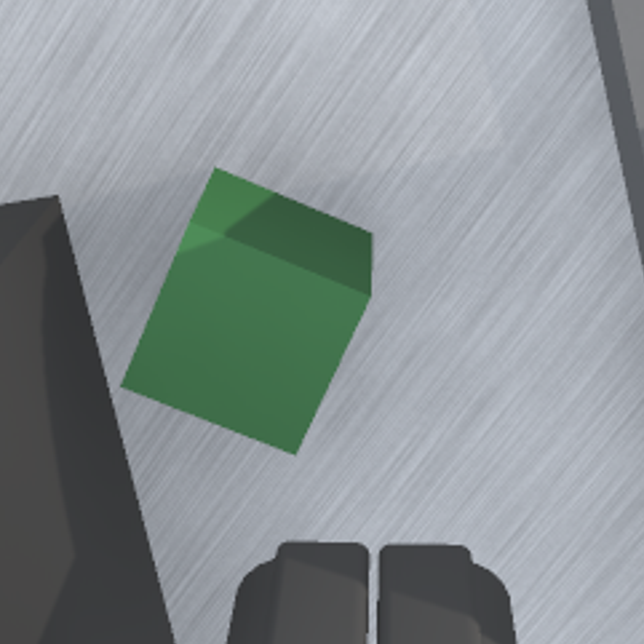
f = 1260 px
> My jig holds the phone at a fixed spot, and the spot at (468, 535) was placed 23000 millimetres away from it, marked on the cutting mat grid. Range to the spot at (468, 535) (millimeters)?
That 23000 millimetres doesn't fit this picture. I'd estimate 188 millimetres.
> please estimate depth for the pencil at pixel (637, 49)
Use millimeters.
150 millimetres from the camera.
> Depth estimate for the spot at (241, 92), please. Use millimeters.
Roughly 164 millimetres from the viewpoint.
